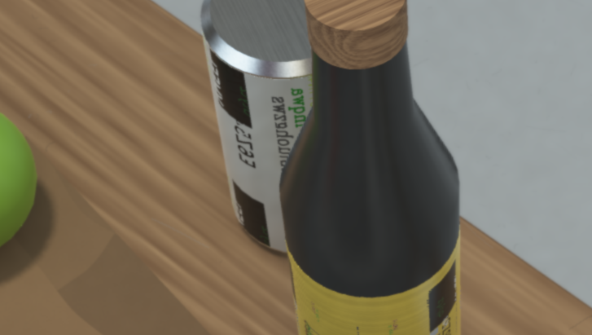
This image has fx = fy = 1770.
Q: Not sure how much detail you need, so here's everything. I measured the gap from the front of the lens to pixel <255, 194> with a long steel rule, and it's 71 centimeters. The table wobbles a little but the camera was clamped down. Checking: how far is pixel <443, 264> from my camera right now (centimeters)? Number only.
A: 59.1
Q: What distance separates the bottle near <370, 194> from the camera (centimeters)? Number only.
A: 55.5
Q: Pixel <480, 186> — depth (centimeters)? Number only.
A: 163.2
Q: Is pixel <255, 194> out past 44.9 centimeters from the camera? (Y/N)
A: Y.
